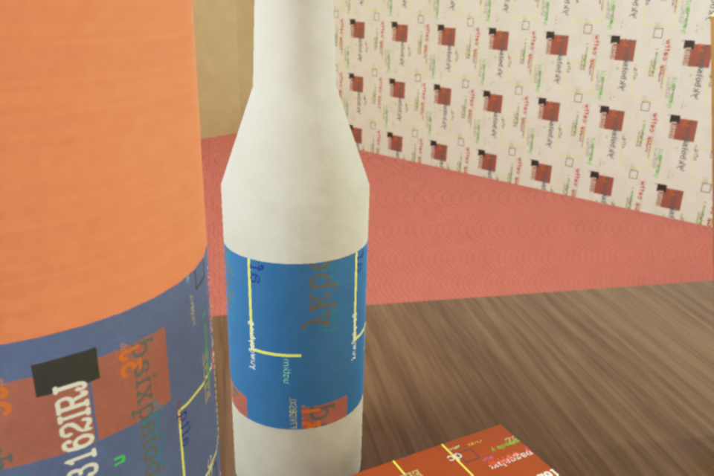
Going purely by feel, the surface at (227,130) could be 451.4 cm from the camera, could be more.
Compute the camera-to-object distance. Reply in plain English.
Around 405.6 cm.

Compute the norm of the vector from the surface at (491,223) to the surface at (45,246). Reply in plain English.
The distance is about 257.6 cm.

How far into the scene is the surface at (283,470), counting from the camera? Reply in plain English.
I'd say 28.6 cm.

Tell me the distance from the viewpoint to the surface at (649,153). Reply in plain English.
272.9 cm, roughly.

